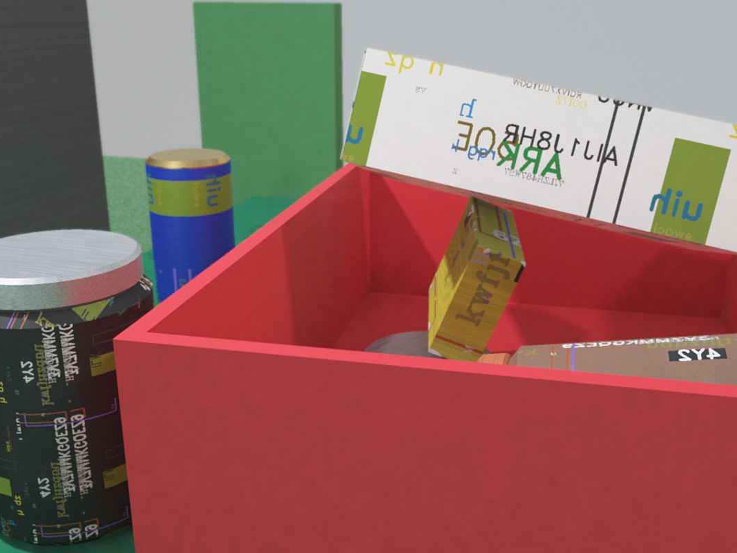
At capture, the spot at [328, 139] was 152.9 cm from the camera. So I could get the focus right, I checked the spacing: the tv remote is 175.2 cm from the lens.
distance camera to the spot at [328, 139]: 152.9 cm
